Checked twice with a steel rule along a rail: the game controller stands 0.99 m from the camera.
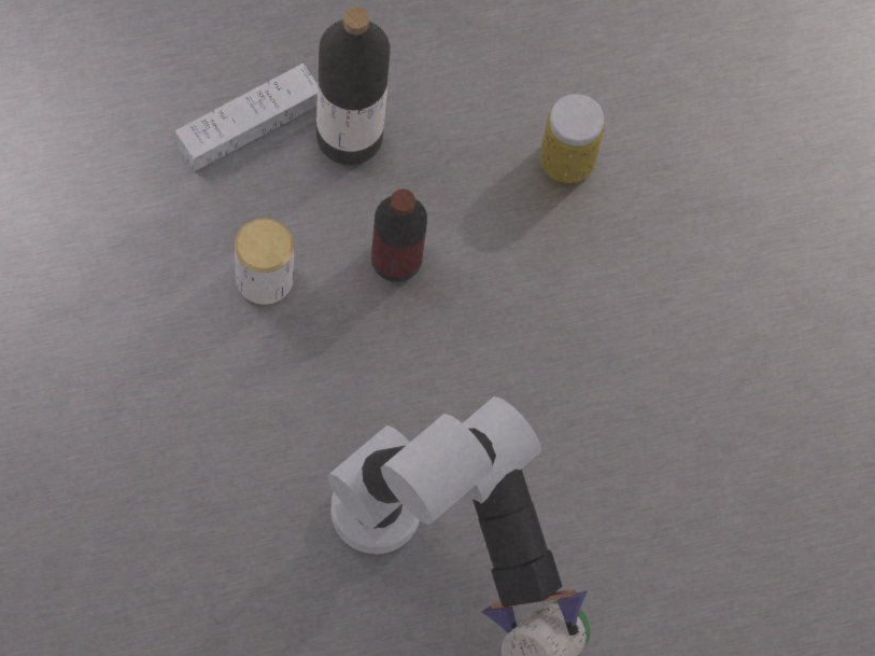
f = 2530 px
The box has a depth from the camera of 3.29 m.
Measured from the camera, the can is 3.14 m away.
